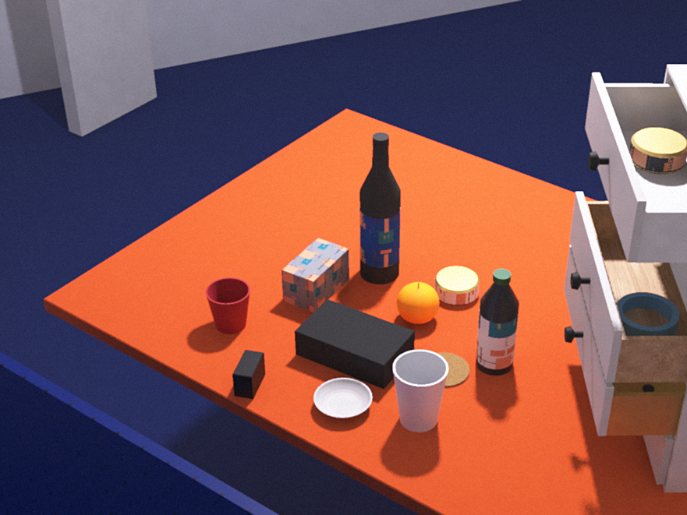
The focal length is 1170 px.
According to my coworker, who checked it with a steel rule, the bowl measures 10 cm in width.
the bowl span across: 10 cm.
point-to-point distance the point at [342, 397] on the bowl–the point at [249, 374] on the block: 17 cm.
